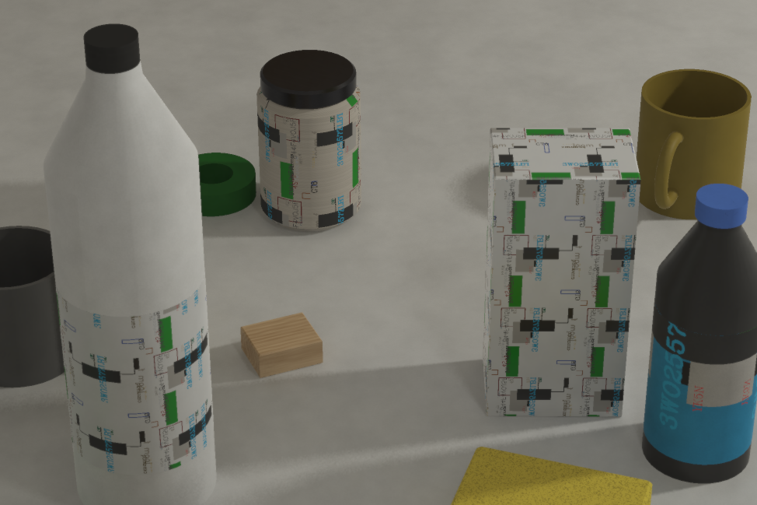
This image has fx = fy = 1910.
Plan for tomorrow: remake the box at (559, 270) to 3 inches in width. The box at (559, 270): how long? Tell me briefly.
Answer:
7.5 inches, roughly.
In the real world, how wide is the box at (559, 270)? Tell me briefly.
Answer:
Just about 3.6 inches.
